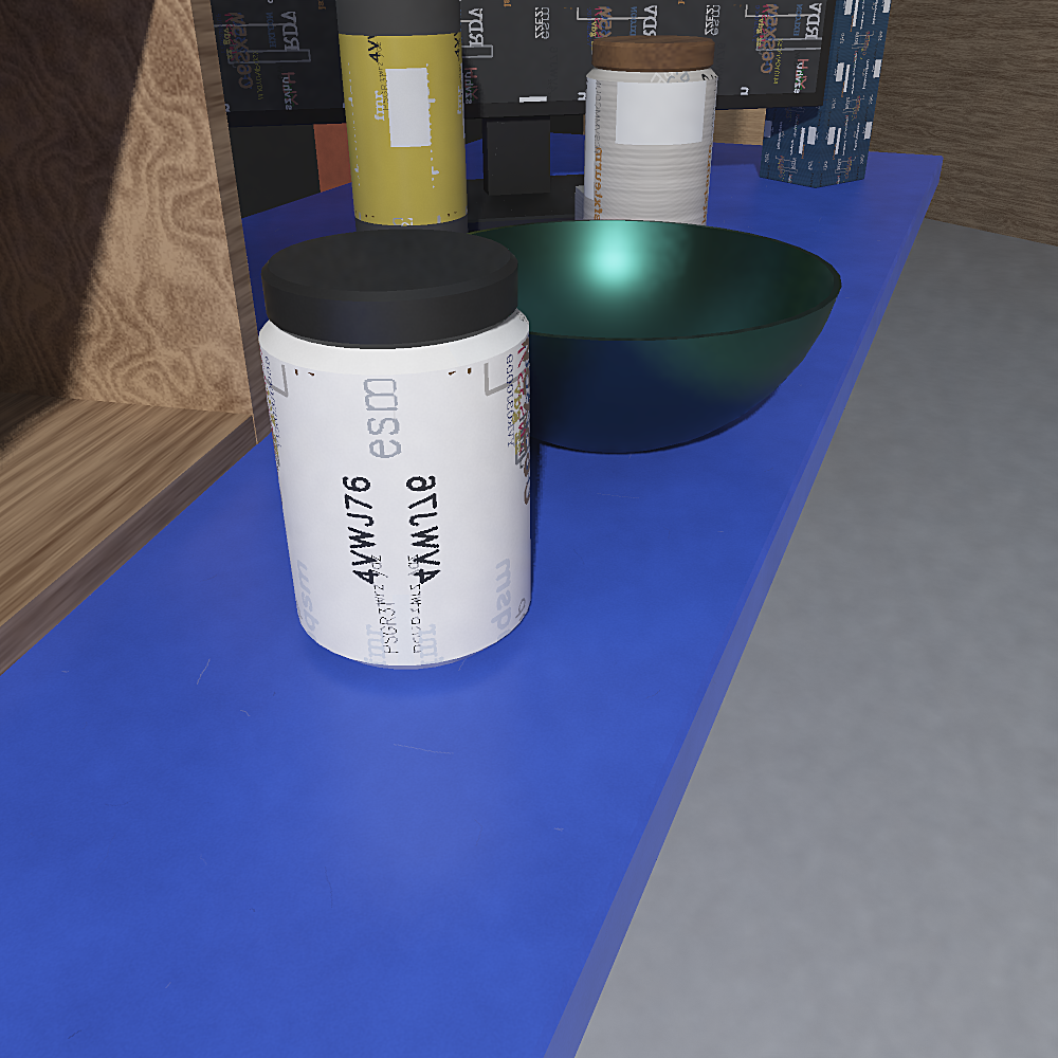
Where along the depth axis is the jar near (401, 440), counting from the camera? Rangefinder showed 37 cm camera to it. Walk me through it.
Distance from the camera ≈ 37.0 cm (from the question)
So the depth is 37.0 cm.
